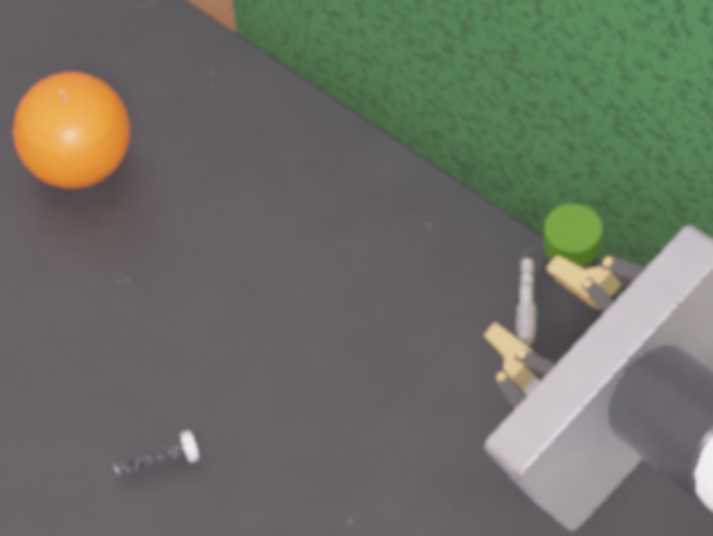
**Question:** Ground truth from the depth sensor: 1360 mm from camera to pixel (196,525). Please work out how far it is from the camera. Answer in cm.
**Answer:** 136 centimeters

